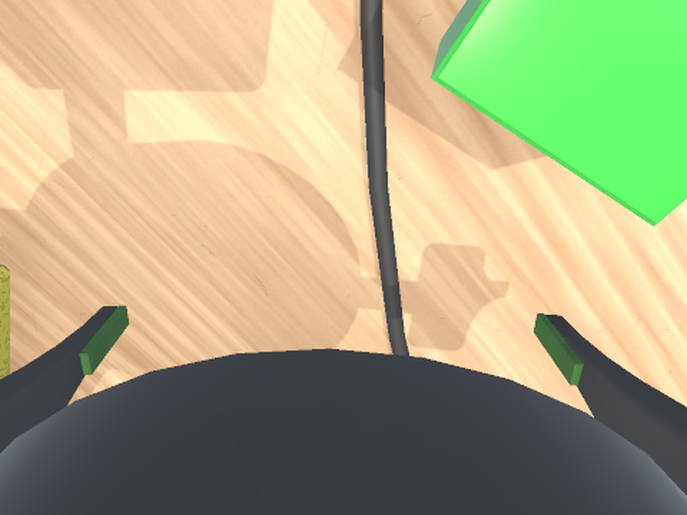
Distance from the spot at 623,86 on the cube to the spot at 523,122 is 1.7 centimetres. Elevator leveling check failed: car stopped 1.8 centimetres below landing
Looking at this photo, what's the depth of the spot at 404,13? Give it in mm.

139

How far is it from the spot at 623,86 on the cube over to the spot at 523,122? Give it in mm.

17

